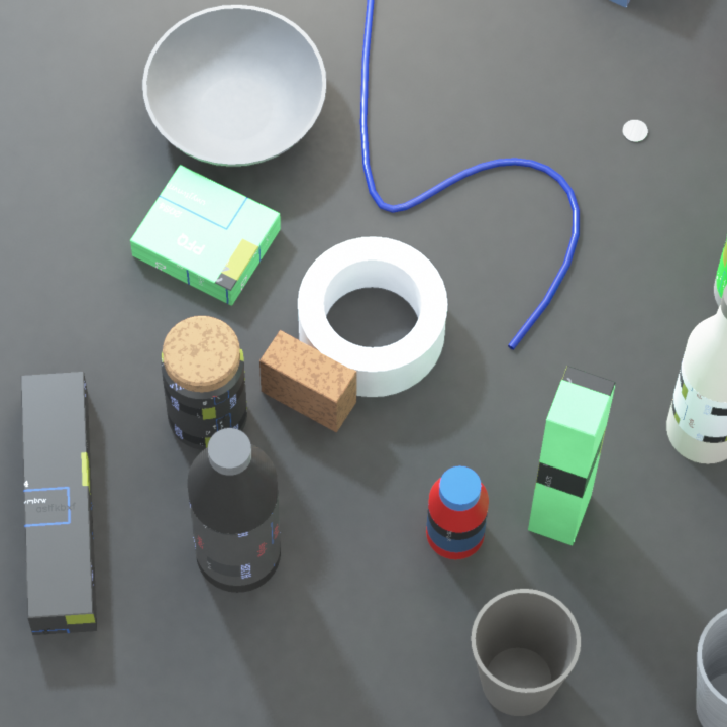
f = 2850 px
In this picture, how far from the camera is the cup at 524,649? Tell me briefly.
The depth of the cup at 524,649 is 212 centimeters.
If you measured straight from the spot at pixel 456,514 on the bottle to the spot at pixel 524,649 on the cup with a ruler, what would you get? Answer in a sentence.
Taking depth into account, the spot at pixel 456,514 on the bottle and the spot at pixel 524,649 on the cup are 12 centimeters apart.
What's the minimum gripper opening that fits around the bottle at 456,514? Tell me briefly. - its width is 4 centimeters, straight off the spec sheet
Measured across, the bottle at 456,514 comes to 4 centimeters.
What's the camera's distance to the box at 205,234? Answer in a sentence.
In camera coordinates, the box at 205,234 has a depth of 212 centimeters.
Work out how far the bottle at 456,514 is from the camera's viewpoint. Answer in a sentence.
In camera coordinates, the bottle at 456,514 has a depth of 197 centimeters.
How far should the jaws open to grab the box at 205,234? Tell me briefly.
In reality, the box at 205,234 is 9 centimeters wide.
